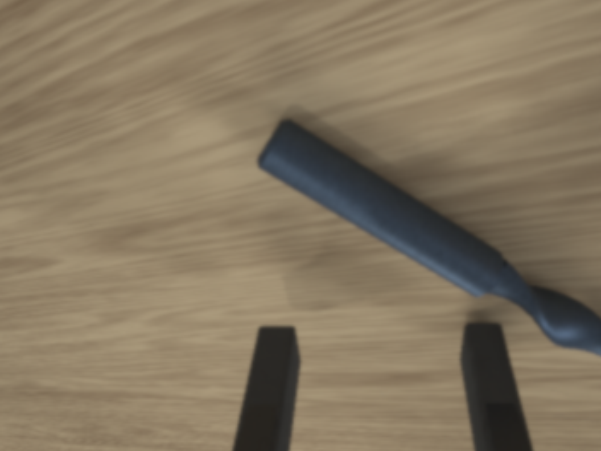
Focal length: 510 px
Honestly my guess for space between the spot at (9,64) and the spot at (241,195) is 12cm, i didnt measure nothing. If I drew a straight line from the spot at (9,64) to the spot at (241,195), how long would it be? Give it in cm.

approx. 5.5cm

